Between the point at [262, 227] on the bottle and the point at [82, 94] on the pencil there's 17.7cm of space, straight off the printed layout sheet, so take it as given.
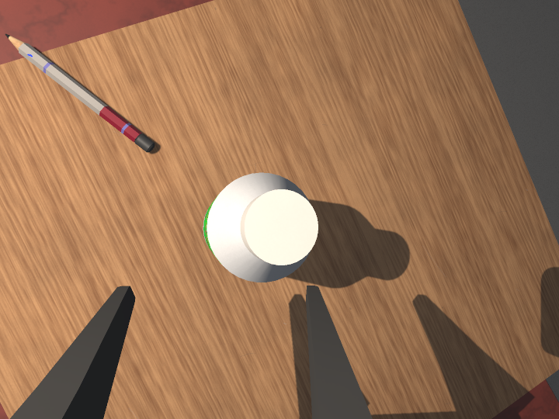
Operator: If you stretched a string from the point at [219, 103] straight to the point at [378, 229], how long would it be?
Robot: 15.8cm
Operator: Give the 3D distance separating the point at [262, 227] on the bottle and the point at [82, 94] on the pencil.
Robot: 17.7cm
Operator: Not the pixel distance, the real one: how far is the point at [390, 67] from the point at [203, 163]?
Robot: 17.4cm
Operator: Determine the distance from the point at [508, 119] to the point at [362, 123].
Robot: 127.9cm
